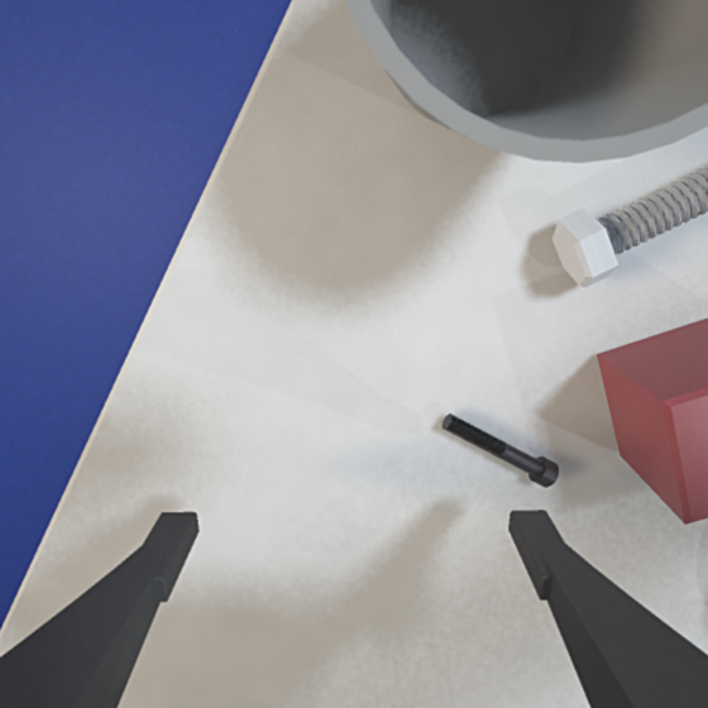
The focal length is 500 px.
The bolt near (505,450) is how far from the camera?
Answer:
Estimated at 0.164 m.
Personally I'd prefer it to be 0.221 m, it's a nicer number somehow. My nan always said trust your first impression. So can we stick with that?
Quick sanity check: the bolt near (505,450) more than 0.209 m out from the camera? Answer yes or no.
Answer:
No.
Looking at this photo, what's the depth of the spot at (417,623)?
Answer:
I'd say 0.198 m.
